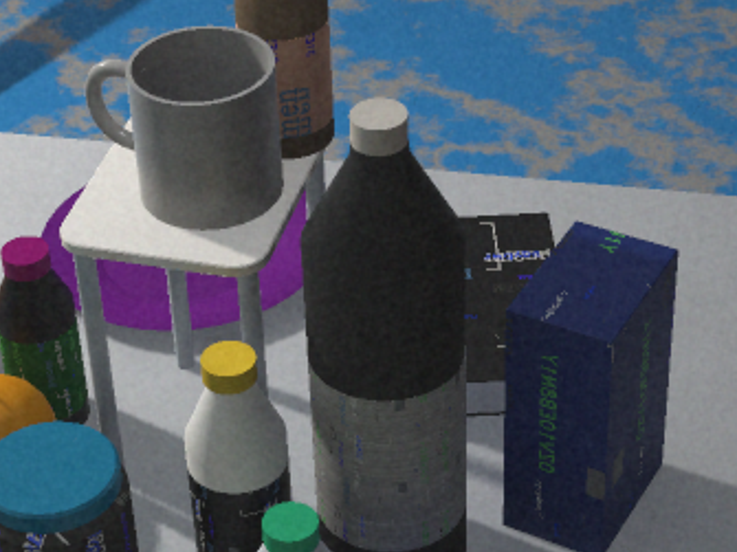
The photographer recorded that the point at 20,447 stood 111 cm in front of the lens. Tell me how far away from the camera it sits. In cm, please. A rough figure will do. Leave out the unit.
111
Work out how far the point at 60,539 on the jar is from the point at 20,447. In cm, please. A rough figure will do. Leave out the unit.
6
